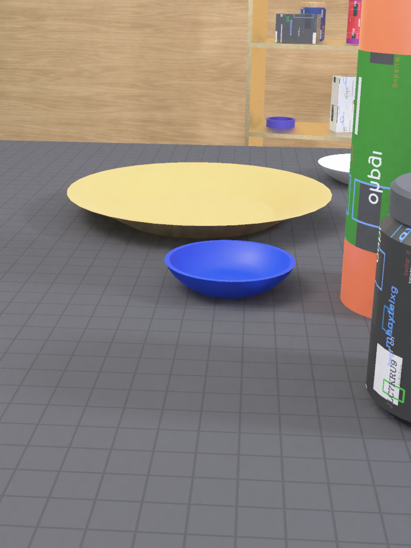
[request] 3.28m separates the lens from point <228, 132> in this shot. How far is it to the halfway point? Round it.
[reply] That comes to 1.64m.
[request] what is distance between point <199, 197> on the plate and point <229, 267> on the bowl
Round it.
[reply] It comes to 0.19m.
